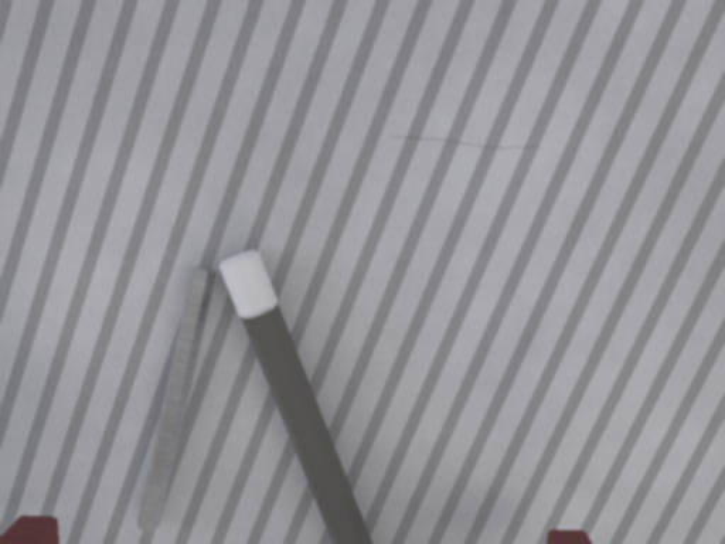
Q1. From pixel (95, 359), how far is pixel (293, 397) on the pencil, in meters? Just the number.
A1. 0.051

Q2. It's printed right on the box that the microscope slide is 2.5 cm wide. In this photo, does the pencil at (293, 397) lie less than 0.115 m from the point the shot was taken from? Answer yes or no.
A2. no

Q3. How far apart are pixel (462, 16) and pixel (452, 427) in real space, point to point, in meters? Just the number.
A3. 0.096

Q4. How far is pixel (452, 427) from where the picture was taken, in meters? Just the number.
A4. 0.147

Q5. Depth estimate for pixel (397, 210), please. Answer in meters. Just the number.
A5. 0.138

